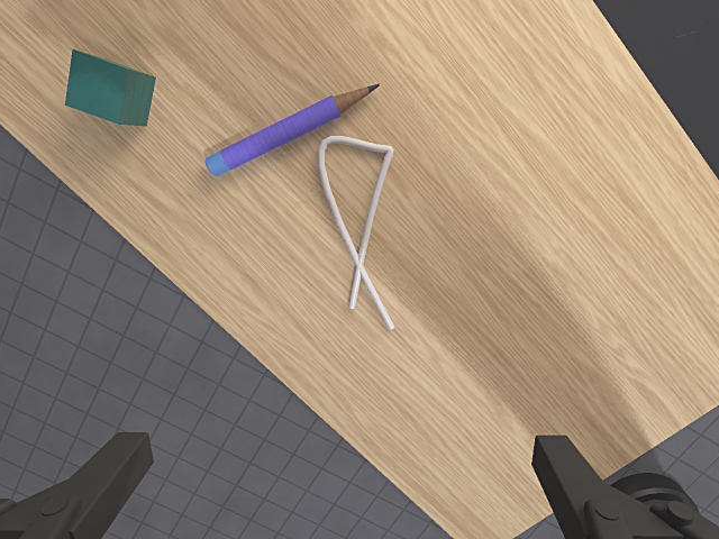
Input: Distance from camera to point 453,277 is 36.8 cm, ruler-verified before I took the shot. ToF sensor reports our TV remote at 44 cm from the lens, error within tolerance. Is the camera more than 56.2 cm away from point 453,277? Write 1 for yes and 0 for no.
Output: 0
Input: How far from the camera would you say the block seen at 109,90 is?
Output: 30.6 cm
